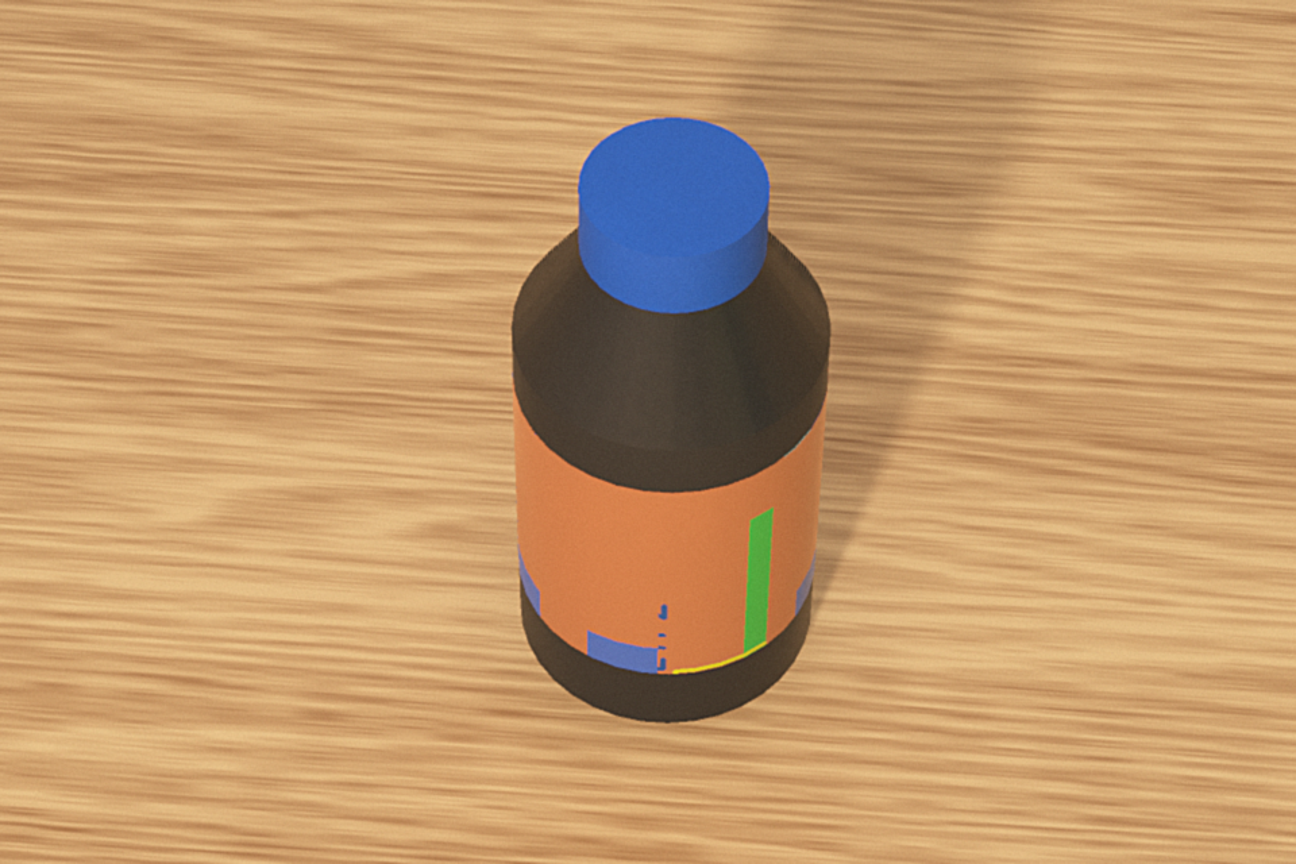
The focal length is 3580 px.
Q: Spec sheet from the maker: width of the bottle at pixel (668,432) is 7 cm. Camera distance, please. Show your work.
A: Real span ≈ 7.0 cm (given)
Edge pixels: (513, 420), (824, 420)
Span in pixels = 824 - 513 = 311 px
Distance from the camera = focal length * real span / span in pixels = 3580 * 7.0 / 311 = 80.6 cm
